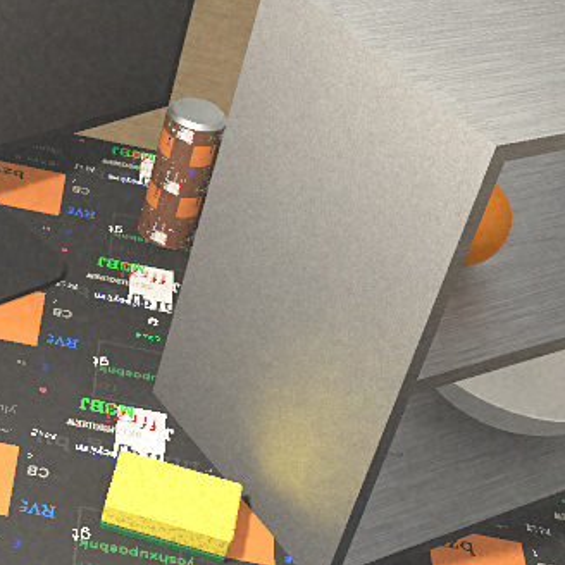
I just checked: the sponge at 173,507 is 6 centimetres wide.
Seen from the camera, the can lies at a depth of 134 centimetres.
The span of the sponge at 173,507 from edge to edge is 6 centimetres.
